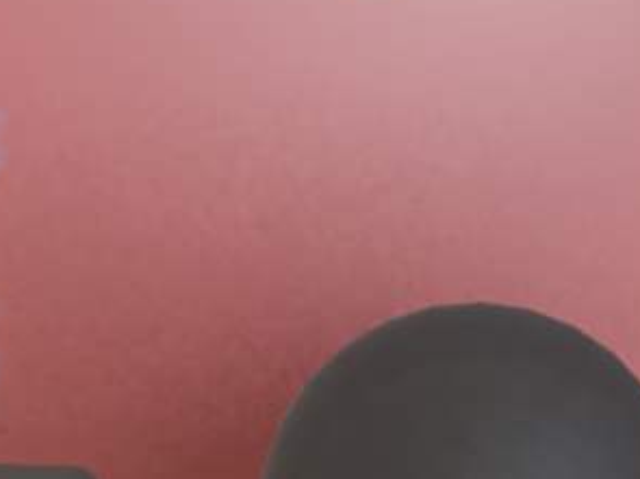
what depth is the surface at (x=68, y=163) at ~18.2 cm.
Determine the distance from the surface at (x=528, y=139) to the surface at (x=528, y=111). ~0.3 cm.
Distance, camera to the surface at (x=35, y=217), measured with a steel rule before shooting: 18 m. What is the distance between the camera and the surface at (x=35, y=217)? 18 m can't be right. It looks like about 18.3 cm.
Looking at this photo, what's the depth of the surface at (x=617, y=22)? ~17.9 cm.
